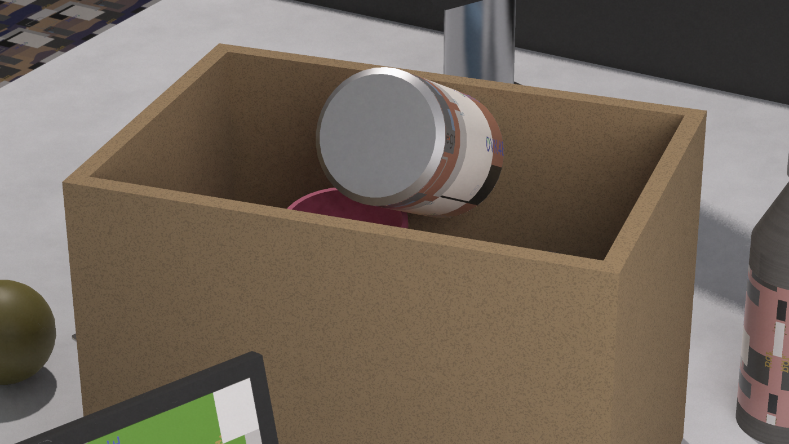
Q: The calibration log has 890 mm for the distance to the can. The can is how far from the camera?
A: 890 mm
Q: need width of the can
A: Approx. 59 mm
